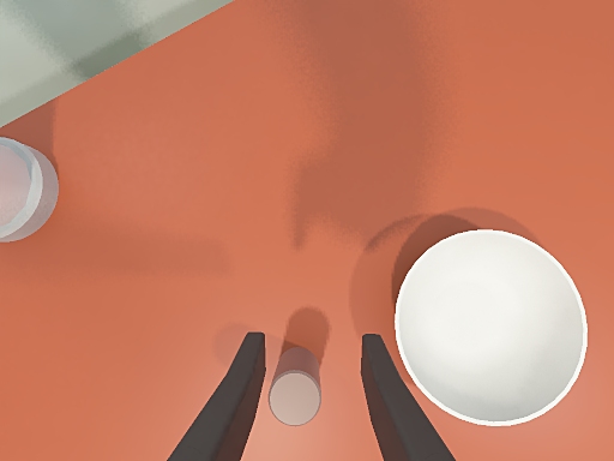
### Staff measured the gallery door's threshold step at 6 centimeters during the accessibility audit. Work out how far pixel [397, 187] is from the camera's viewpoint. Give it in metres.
0.281 meters

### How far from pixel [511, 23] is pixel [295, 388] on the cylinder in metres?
0.371 meters

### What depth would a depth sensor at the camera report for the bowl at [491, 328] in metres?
0.263 meters

